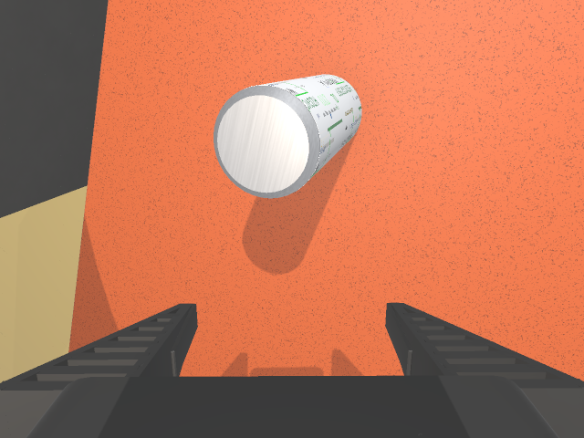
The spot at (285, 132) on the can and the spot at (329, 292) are 8 inches apart.
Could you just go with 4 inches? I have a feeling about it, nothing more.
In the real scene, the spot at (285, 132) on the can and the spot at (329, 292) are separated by 8 inches, point to point.
